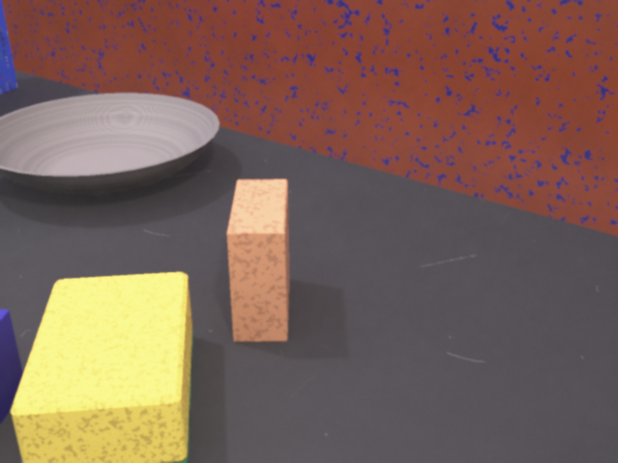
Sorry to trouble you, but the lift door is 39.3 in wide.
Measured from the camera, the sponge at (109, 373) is 12.8 in away.
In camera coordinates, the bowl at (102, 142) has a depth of 26.2 in.
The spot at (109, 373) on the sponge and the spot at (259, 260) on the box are 3.9 in apart.
